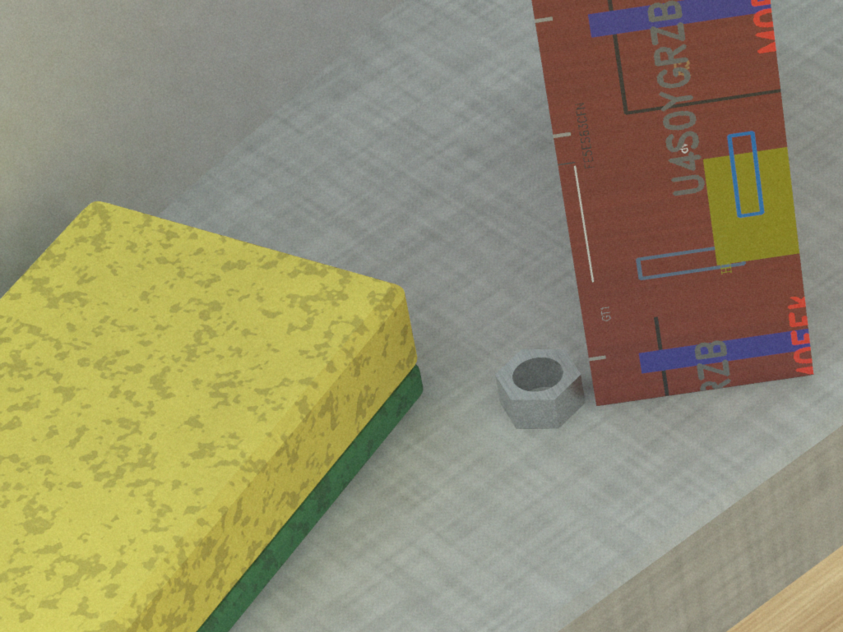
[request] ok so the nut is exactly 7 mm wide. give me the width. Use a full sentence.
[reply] The nut measures 7 mm across.
